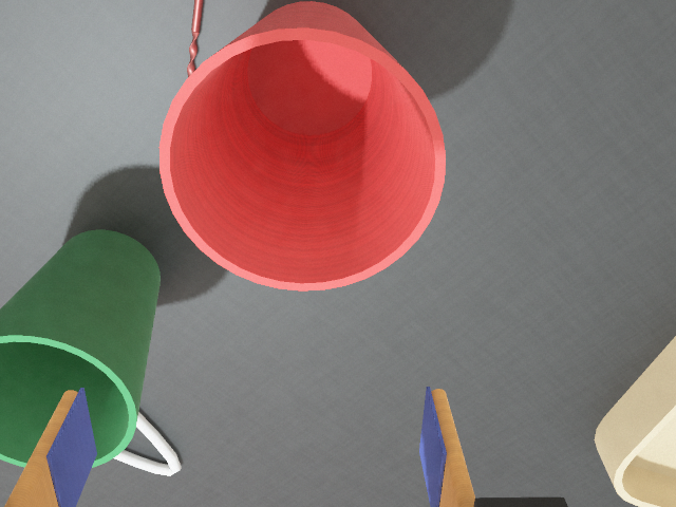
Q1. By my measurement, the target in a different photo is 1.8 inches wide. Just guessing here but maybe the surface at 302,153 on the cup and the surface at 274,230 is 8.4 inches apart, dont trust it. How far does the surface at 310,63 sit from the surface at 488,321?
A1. 6.6 inches

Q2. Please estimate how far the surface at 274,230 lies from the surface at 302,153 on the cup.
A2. 2.2 inches

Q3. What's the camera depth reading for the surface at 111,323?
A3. 9.9 inches

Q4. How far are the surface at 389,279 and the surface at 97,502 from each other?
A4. 10 inches

